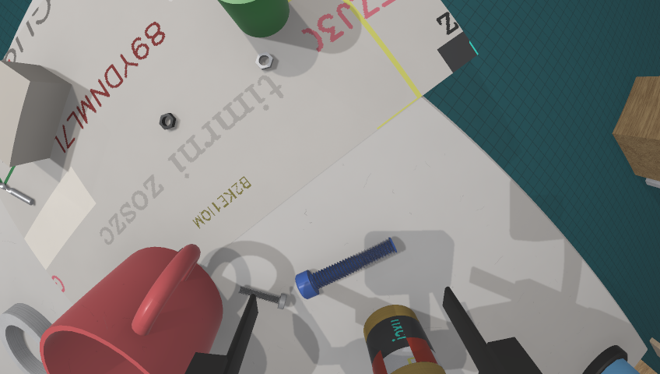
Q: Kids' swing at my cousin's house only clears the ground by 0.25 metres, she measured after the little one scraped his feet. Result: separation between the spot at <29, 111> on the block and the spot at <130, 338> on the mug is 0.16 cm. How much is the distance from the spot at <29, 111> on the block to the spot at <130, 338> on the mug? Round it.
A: Roughly 0.16 metres. The 0.16 cm figure must have the wrong number or unit.
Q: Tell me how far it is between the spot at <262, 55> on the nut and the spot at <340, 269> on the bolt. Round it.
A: 0.14 metres
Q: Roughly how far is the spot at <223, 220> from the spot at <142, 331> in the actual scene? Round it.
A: 0.1 metres
